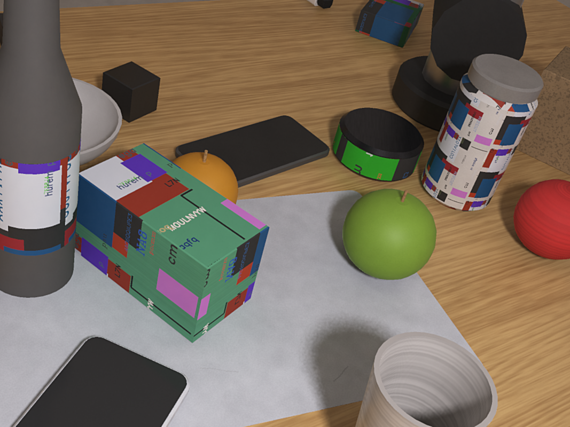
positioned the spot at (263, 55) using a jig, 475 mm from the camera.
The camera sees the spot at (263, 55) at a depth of 475 mm.
